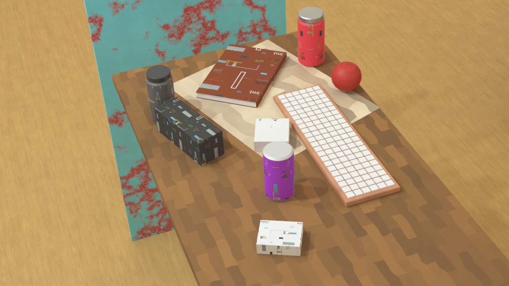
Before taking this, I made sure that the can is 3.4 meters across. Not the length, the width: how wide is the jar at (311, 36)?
About 0.07 meters across.
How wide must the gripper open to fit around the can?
About 0.06 meters, going by the photo. Is 3.4 meters a typo?
